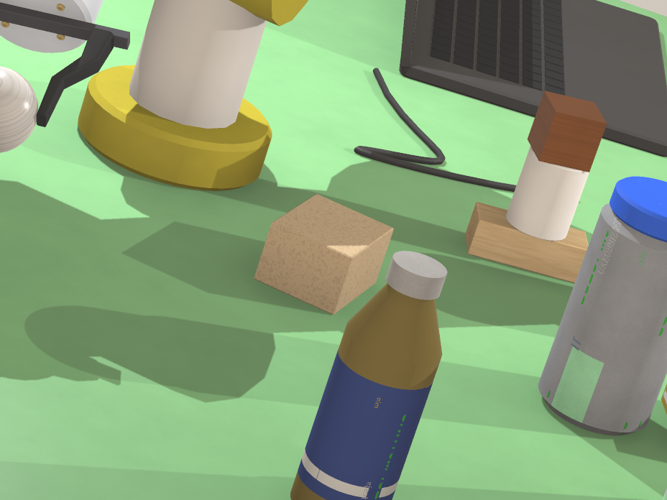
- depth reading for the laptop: 2.4 m
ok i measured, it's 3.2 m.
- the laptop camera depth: 3.2 m
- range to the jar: 2.3 m
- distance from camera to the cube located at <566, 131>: 2.6 m
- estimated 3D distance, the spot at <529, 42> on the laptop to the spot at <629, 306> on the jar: 0.9 m
